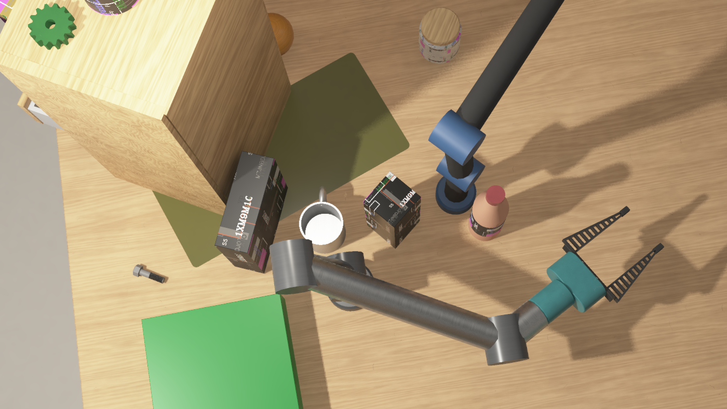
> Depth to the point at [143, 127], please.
137 cm
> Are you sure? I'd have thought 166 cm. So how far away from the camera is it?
137 cm
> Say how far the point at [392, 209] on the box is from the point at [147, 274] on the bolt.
48 cm
